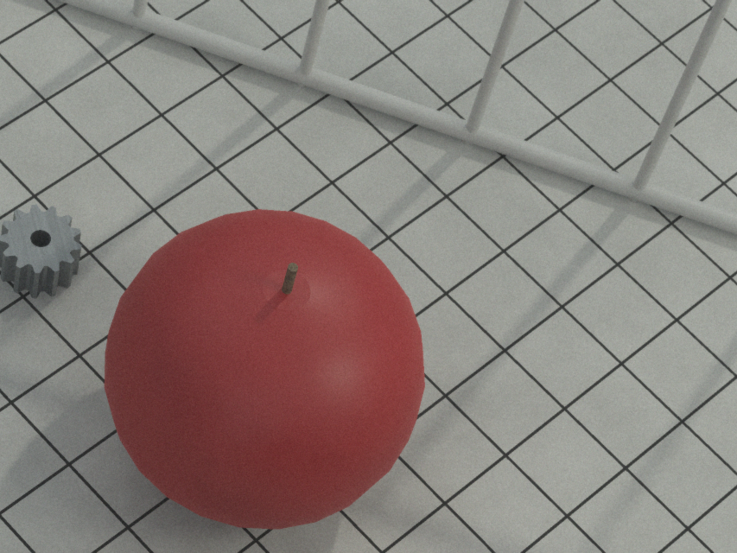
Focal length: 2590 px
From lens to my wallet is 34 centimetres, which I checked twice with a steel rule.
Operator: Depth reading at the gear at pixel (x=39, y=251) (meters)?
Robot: ~0.695 m.
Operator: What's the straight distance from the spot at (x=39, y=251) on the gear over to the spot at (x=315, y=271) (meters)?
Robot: ~0.098 m.
